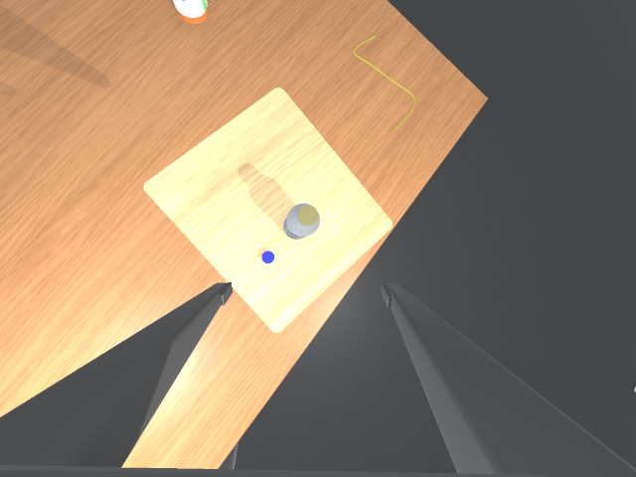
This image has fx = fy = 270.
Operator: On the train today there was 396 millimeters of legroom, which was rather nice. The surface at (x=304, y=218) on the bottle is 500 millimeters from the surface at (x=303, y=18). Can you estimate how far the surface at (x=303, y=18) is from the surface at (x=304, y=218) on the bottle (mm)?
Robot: 500 millimeters
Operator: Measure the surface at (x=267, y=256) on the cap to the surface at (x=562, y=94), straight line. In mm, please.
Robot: 2012 millimeters
